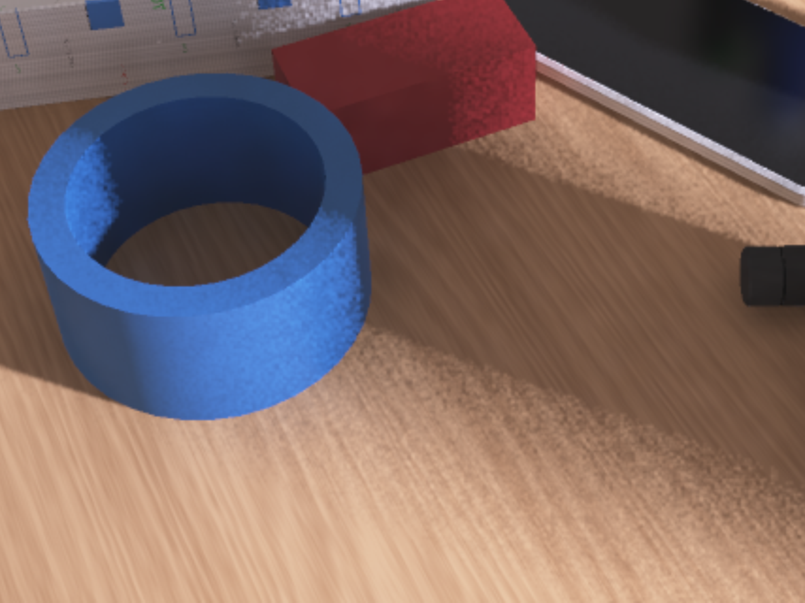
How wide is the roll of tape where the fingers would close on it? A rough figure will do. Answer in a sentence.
I'd say 4 in.
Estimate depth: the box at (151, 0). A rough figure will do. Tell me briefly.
22 in, roughly.
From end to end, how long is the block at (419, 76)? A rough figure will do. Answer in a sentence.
That's around 3 in.
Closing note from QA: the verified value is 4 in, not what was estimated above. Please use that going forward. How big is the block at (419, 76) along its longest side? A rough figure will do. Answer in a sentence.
It's 4 in long.
